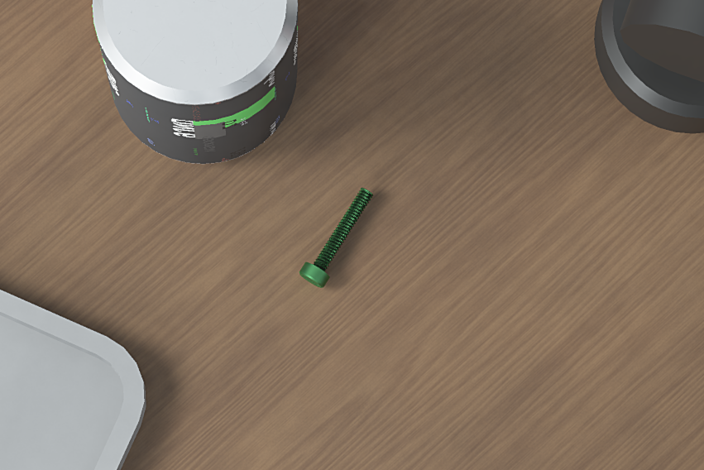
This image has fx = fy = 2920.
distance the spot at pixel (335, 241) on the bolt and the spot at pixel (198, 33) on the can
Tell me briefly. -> About 5 inches, straight-line.
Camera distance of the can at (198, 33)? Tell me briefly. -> I'd say 41.4 inches.
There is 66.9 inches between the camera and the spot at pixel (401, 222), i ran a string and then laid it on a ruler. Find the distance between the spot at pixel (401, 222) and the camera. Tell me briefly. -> 66.9 inches, going by the figure you gave.
